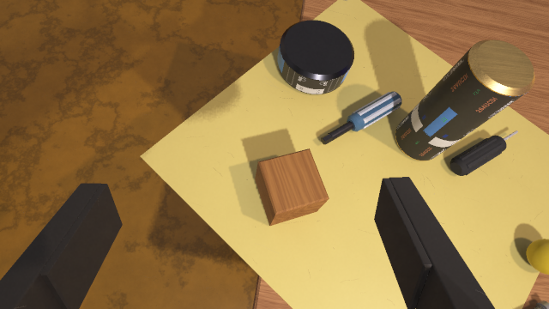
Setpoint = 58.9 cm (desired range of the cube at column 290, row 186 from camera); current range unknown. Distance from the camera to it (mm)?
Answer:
281 mm
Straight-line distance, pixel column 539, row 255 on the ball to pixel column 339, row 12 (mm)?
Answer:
351 mm
